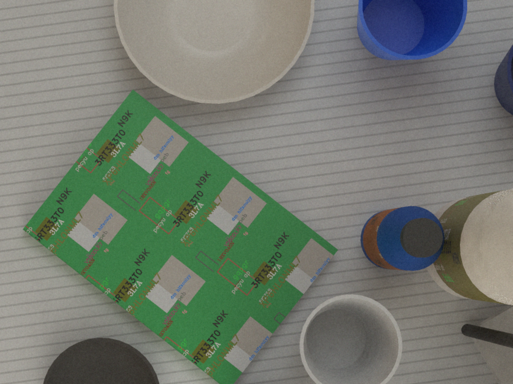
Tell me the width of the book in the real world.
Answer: 5.9 inches.
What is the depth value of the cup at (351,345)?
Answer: 49.2 inches.
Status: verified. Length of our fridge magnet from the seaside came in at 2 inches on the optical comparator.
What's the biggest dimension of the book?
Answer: 8.7 inches.
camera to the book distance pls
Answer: 48.8 inches.
